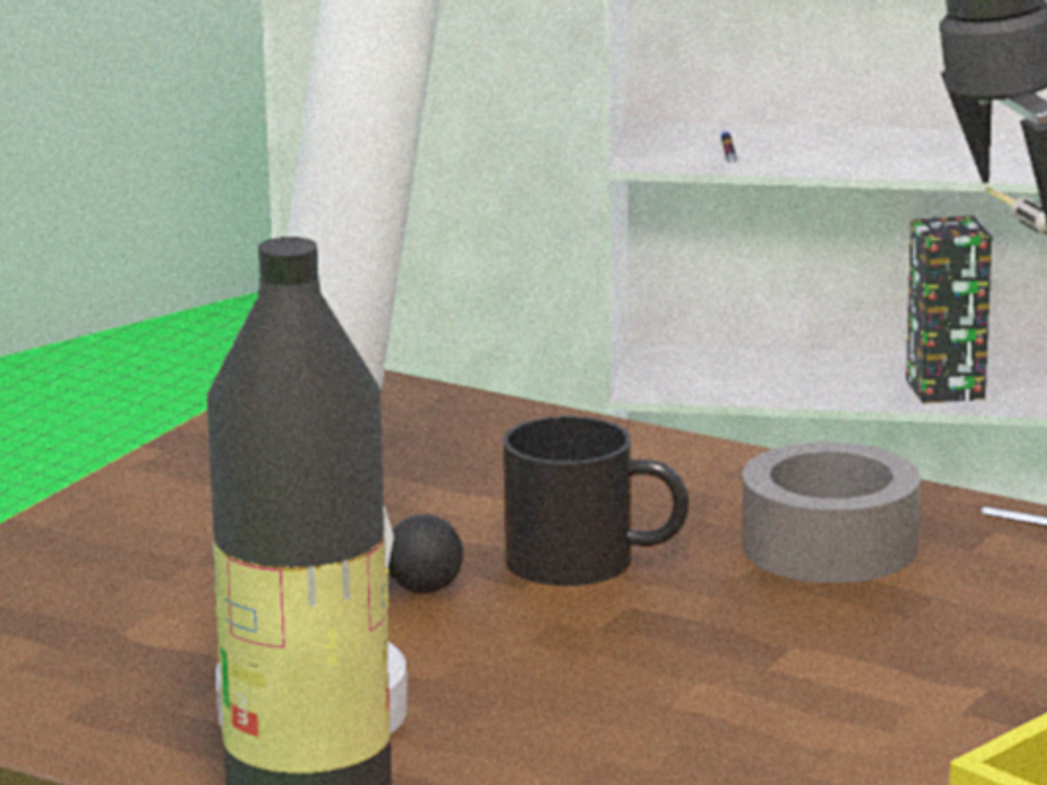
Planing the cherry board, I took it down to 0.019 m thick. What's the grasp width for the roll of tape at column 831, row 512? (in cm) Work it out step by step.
Depth ≈ 216.2 cm
Opposite edges: (742, 512), (918, 512)
Apparent size = 918 - 742 = 176 px
Focal length ≈ 3550 px
Physical size = depth · apparent size / focal length = 216.2 · 176 / 3550 = 10.7 cm
